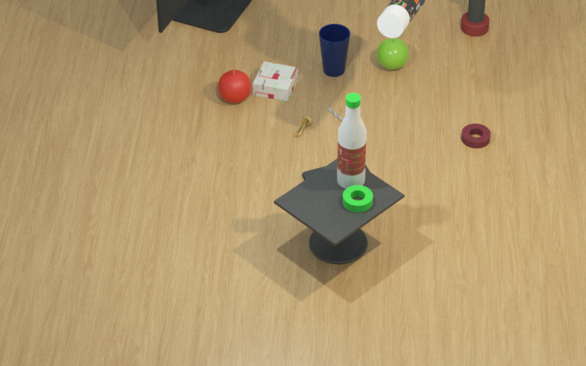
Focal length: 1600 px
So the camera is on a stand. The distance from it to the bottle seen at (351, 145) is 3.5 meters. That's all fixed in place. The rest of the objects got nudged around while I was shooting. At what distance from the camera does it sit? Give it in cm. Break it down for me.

Depth ≈ 350.0 cm, as given
There's nothing to calculate: the depth is 350.0 cm.
